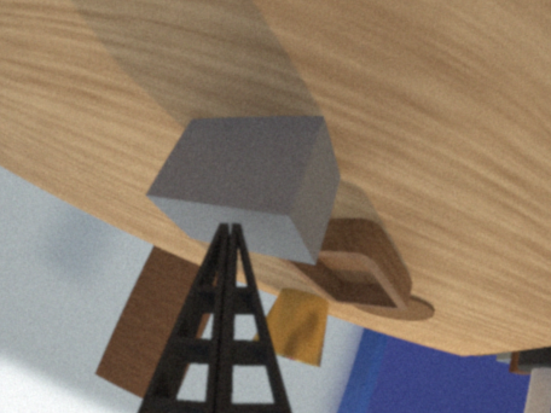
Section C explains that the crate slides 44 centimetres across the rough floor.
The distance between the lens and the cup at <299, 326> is 32.9 centimetres.
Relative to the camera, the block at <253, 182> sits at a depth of 11.4 centimetres.
